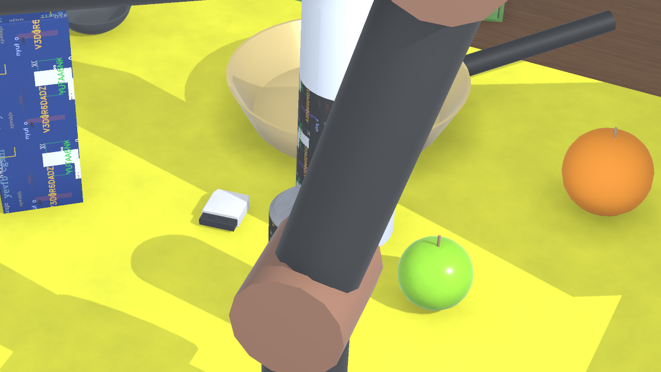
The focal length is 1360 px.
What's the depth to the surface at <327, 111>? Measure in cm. 109 cm
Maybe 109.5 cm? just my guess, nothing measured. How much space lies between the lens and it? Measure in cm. 109 cm
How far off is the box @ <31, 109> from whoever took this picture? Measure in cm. 114.4 cm
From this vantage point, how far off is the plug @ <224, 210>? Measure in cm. 119.5 cm
